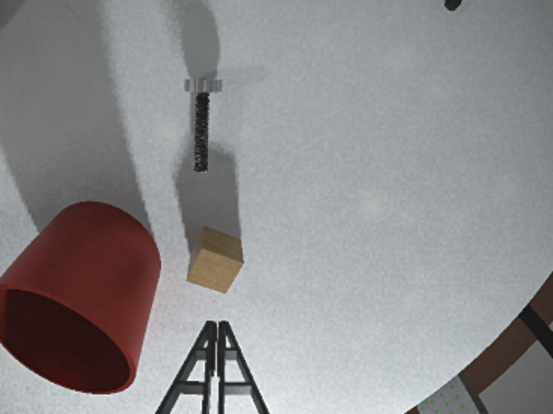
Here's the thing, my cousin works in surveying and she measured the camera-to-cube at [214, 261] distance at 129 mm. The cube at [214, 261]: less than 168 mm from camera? Yep
